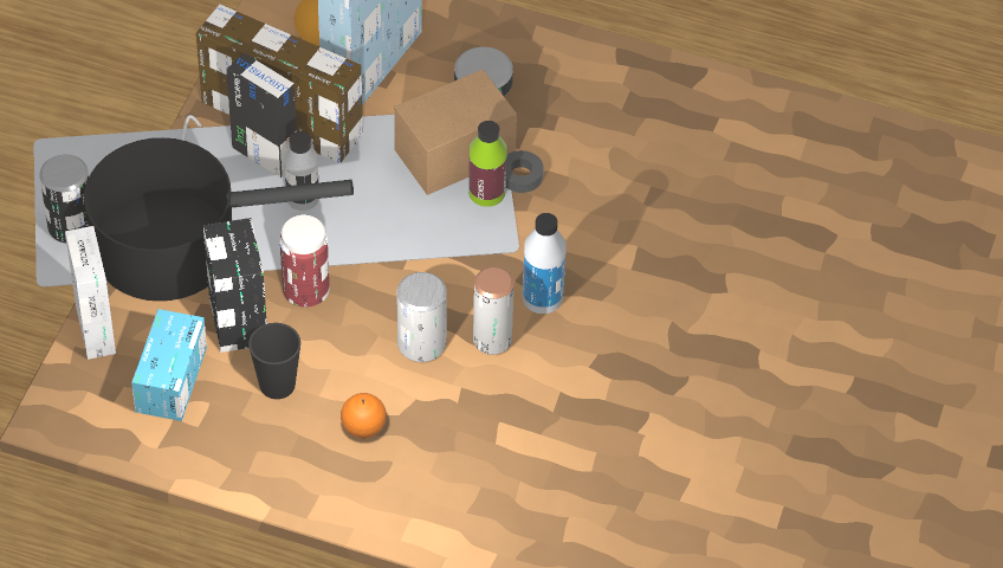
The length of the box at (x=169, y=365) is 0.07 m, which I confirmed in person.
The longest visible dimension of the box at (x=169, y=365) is 0.07 m.
